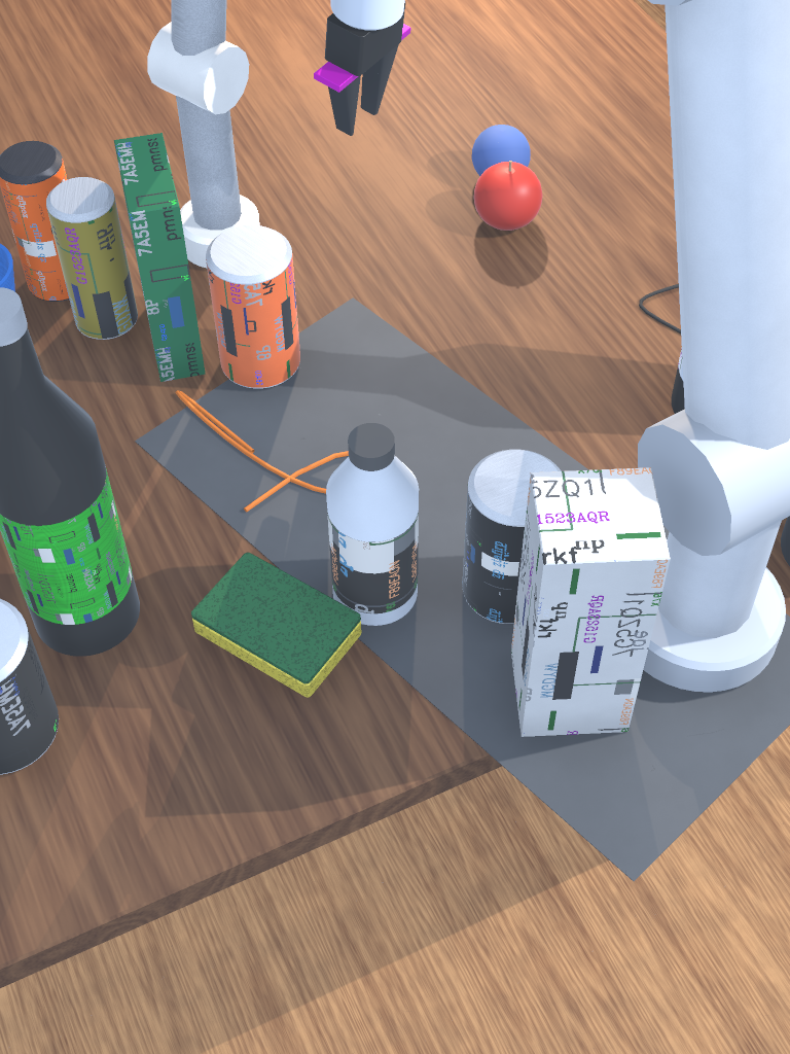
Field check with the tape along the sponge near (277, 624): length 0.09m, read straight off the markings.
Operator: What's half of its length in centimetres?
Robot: 4.5cm.
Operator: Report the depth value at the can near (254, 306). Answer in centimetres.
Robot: 94.2cm.
